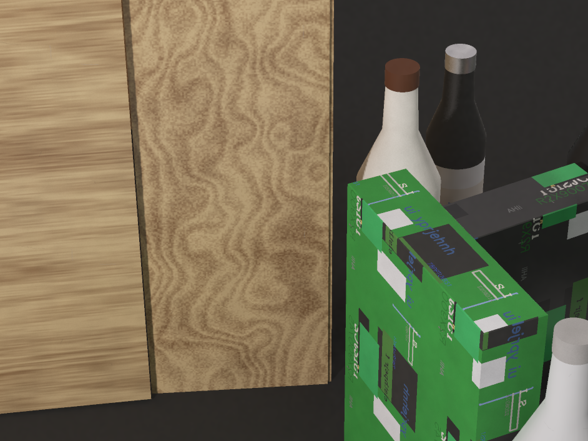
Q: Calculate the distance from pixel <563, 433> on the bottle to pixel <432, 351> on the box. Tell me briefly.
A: approx 12.9 cm
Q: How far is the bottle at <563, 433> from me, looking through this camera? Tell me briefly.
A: Roughly 111.1 cm.
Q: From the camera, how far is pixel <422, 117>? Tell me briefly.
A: 190.8 cm from the camera.
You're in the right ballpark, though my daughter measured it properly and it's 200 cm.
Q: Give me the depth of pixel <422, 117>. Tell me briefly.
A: 200 cm from the camera.
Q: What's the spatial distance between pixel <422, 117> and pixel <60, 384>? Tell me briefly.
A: I get 66.7 cm.
